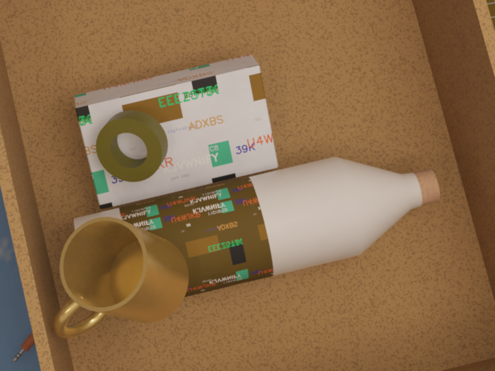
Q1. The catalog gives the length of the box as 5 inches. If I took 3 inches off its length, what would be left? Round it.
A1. 2 inches.

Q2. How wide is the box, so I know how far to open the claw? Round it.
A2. 3 inches.

